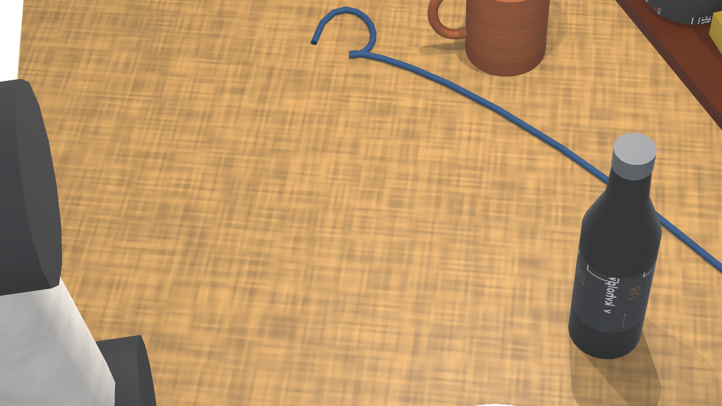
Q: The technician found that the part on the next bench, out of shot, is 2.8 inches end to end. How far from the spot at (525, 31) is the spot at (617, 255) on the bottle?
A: Approx. 13.1 inches.
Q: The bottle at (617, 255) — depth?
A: Approx. 41.6 inches.
